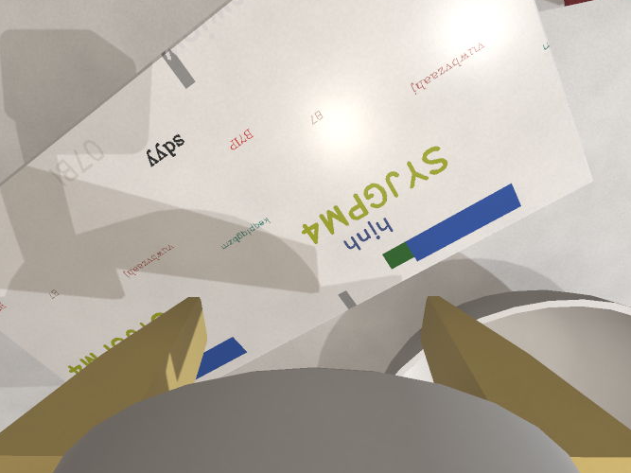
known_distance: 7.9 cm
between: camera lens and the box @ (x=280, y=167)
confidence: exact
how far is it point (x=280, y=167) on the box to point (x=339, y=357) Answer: 9.8 cm
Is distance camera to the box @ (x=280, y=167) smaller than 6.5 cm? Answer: No
